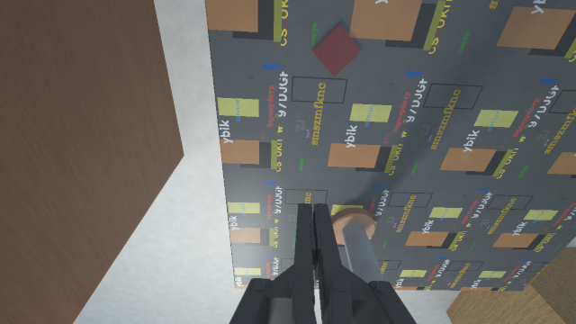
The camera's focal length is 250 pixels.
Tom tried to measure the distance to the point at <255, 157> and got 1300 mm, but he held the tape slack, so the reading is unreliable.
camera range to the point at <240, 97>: 358 mm.
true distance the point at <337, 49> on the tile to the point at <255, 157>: 204 mm.
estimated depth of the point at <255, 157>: 412 mm.
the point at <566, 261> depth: 1478 mm.
